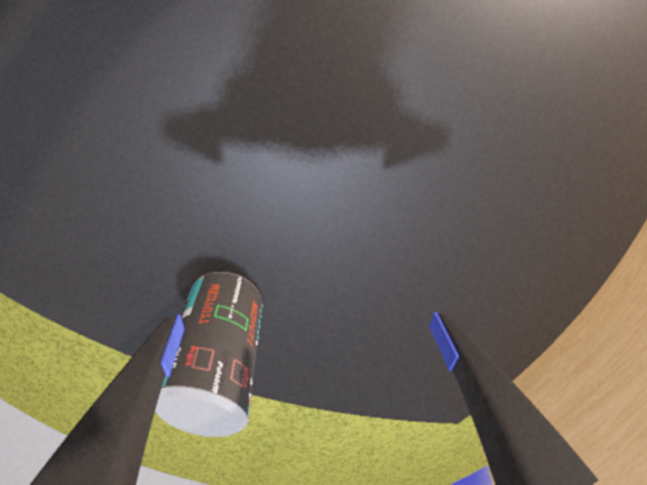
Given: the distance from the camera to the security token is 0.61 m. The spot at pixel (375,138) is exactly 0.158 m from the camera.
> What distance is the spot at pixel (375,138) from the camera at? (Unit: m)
0.158 m
